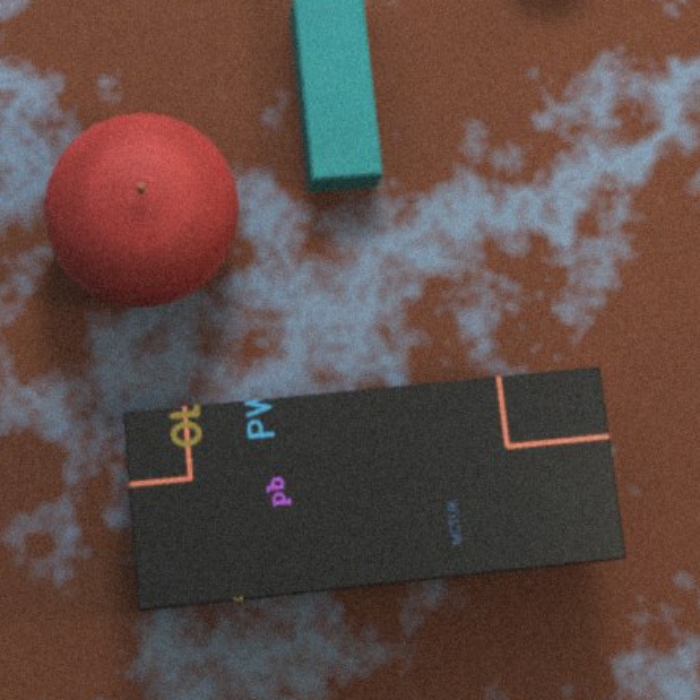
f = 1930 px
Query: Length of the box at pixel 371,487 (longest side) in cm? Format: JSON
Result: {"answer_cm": 19.1}
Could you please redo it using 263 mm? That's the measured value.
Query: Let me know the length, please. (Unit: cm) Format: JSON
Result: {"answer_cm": 26.3}
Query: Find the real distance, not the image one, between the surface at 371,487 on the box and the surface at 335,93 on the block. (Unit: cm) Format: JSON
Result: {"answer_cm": 24.3}
